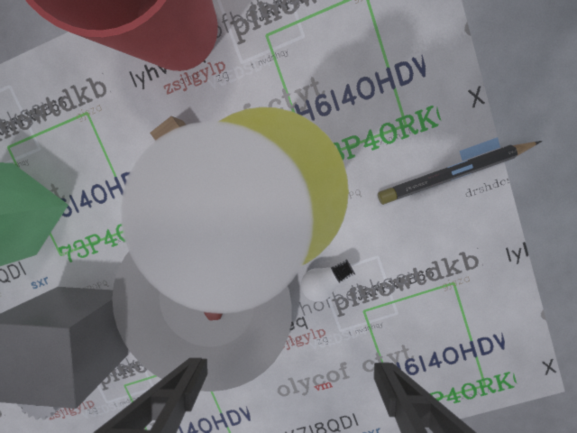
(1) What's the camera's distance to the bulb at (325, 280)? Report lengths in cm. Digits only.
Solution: 21.4
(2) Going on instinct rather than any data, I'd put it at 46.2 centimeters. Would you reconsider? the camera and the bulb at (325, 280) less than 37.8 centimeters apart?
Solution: yes
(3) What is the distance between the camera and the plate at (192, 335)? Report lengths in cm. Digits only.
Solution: 24.7
